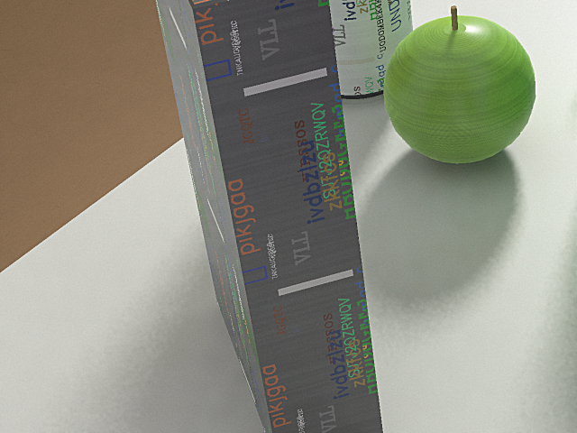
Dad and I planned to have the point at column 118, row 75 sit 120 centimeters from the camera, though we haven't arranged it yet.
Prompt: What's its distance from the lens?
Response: roughly 218.9 centimeters

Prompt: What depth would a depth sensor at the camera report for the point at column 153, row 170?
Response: roughly 66.1 centimeters

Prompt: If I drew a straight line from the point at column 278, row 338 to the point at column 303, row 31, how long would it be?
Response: roughly 10.9 centimeters

